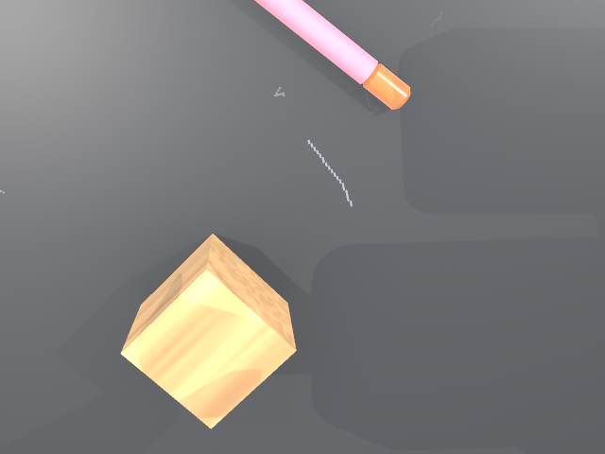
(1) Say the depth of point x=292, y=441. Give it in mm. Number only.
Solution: 189
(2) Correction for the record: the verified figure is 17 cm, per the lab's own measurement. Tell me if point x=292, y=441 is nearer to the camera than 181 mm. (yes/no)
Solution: Yes.
